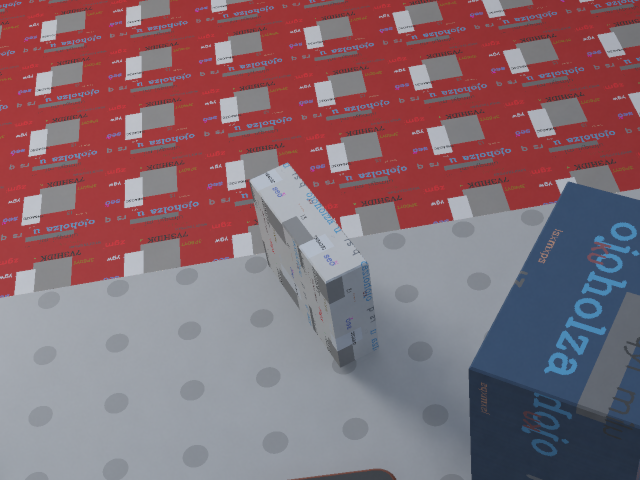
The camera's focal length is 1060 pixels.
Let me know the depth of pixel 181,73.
about 227 centimetres
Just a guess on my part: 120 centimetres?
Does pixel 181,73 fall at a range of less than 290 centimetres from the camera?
yes
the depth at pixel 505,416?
about 38 centimetres
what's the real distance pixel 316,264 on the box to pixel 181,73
about 180 centimetres
